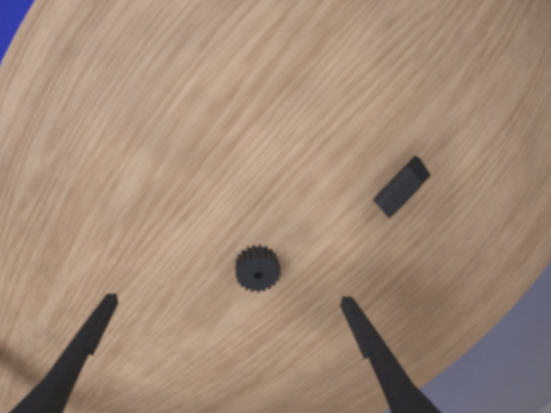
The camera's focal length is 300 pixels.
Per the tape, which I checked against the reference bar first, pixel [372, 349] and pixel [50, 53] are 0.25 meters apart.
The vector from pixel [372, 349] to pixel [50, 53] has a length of 0.25 meters.
